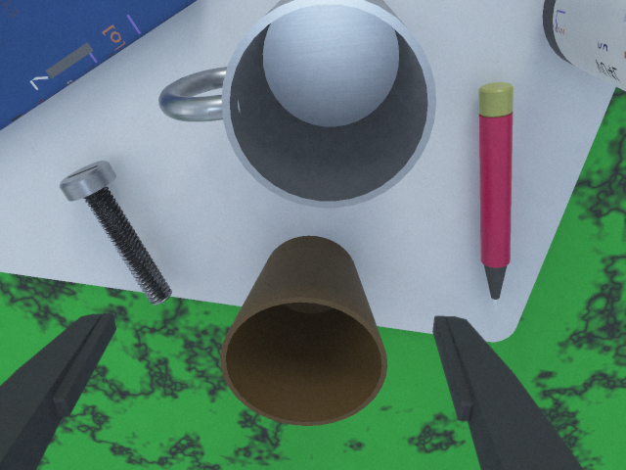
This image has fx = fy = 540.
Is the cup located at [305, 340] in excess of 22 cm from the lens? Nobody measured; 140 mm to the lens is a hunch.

Yes

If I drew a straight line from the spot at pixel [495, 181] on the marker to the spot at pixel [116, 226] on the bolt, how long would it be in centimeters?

22.1 cm

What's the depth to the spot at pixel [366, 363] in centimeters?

30.1 cm

